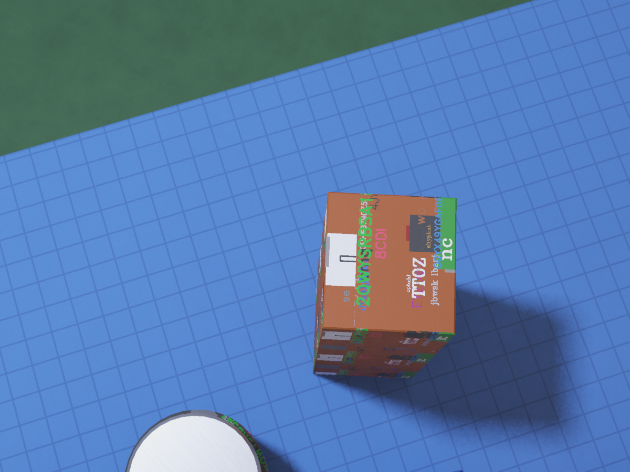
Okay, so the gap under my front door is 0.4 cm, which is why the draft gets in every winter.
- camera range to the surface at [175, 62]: 171.7 cm.
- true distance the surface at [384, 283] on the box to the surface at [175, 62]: 120.4 cm.
